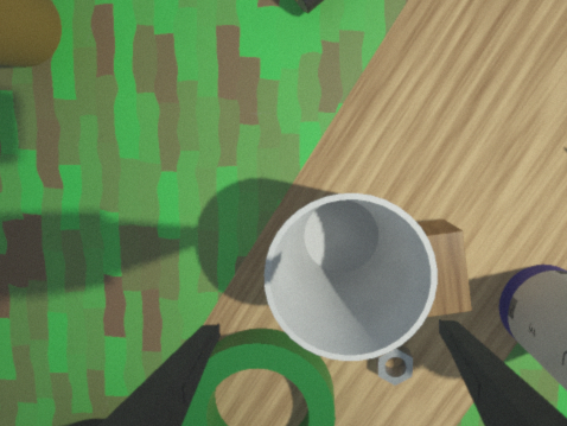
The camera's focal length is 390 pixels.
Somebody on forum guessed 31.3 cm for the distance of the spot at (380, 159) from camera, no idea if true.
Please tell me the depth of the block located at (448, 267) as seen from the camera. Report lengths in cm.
24.8

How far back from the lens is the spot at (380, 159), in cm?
28.1

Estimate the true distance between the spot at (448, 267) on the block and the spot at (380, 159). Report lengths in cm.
9

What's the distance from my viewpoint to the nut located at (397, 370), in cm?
30.2

